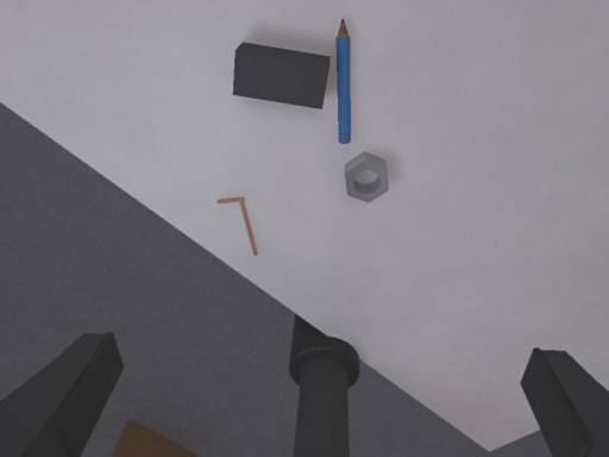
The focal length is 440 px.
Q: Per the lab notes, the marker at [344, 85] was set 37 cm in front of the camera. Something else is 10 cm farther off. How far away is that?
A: 47 cm.
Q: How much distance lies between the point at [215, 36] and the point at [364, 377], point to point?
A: Approx. 176.4 cm.
